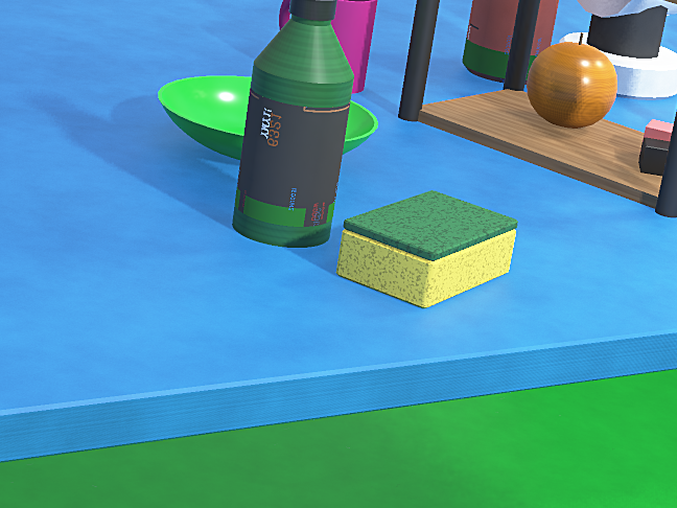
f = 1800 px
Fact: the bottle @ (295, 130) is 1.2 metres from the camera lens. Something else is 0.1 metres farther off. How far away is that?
That would be 1.3 metres.
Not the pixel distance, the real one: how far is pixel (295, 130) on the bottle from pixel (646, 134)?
It comes to 0.429 metres.
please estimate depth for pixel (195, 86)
The camera is 1.467 metres from pixel (195, 86).
